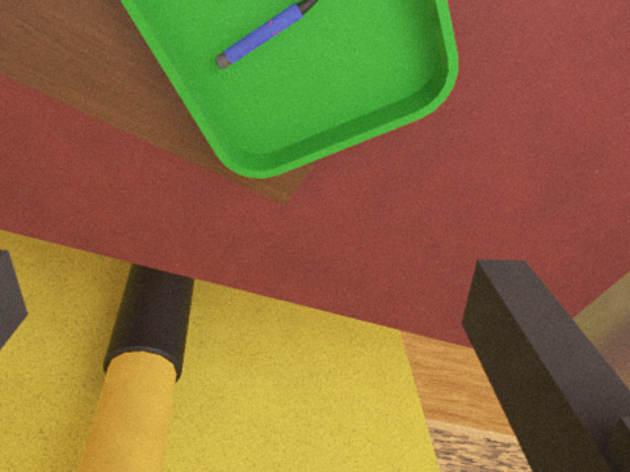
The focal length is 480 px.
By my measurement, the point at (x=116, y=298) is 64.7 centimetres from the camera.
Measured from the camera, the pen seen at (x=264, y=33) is 30.2 centimetres away.
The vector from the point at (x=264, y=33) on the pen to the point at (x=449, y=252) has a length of 26.8 centimetres.
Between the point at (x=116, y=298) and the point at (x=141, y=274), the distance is 11 centimetres.
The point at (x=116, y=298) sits 64.7 centimetres from the camera.
